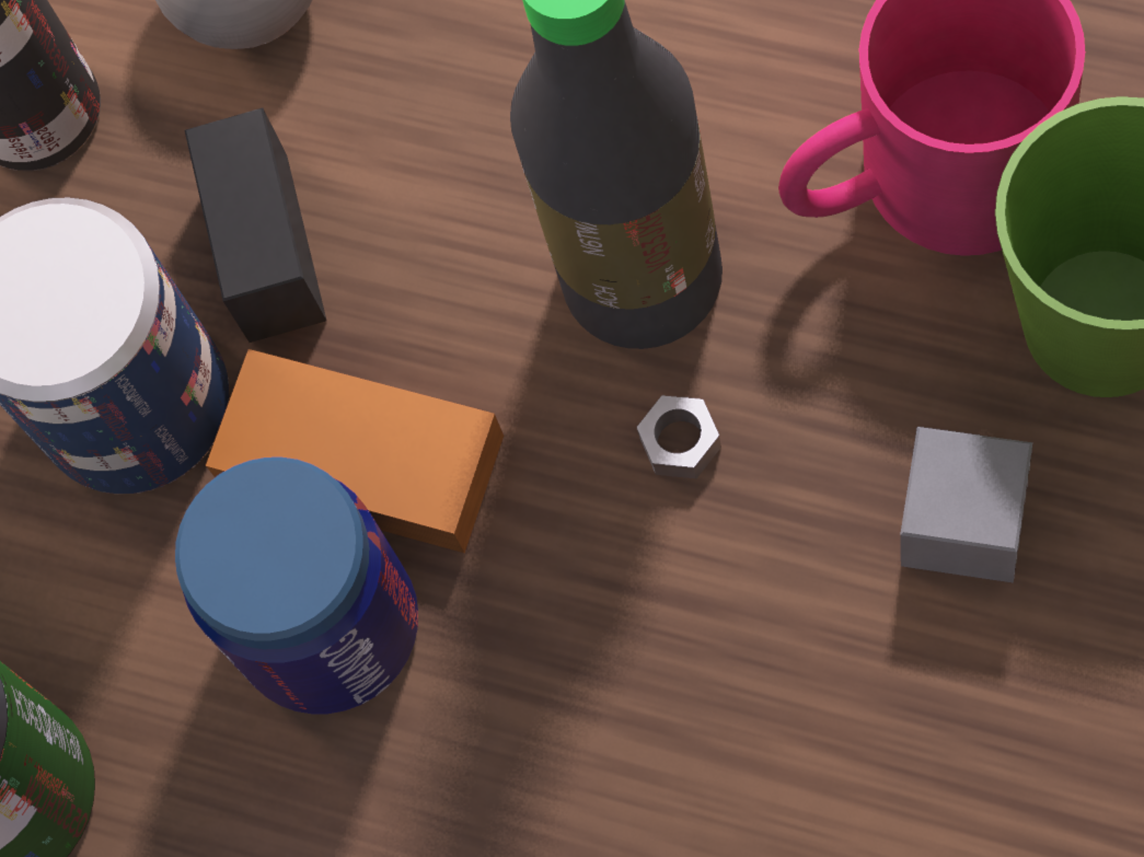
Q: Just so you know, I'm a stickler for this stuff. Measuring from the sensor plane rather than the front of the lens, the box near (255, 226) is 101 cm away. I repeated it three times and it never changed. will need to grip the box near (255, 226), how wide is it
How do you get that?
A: Distance = 101.0 cm, as given
Opposite edges: (208, 236), (300, 214)
Span in pixels = √((300 − 208)² + (236 − 214)²) = 95 px
Focal length ≈ 2770 px
Physical span = distance × span in pixels / focal length = 101.0 × 95 / 2770 = 3.5 cm
